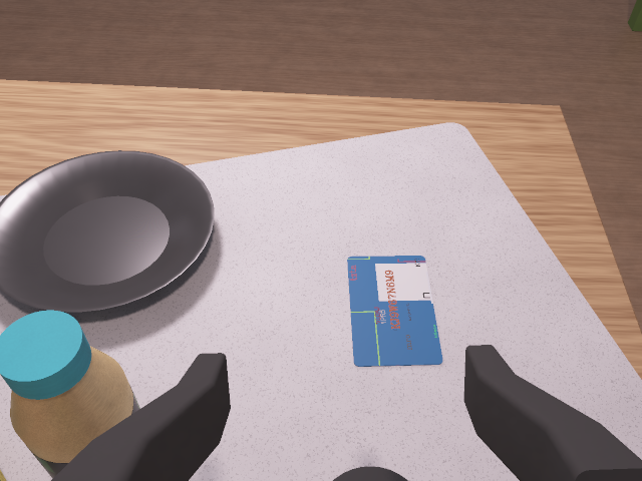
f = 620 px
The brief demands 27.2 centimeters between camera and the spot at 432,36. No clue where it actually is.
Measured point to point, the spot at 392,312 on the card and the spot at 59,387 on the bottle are 21.7 centimeters apart.
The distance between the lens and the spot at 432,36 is 215.7 centimeters.
